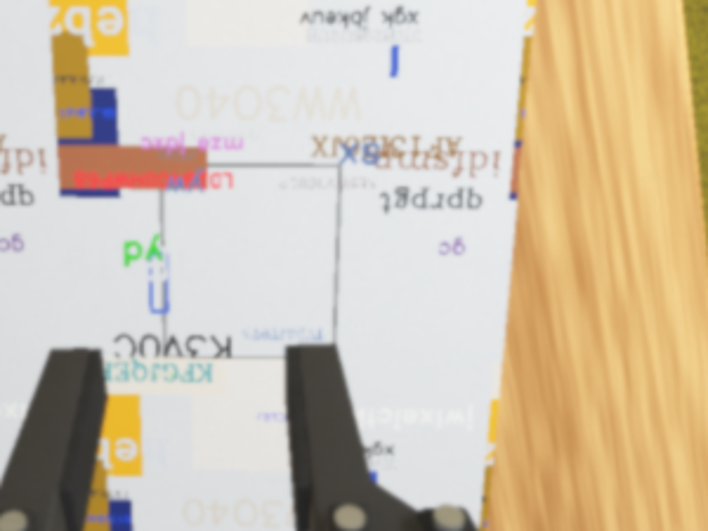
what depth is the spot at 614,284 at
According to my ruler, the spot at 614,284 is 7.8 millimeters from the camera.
I think there's been a mix-up: it looks like 316 millimeters, not 7.8 millimeters.

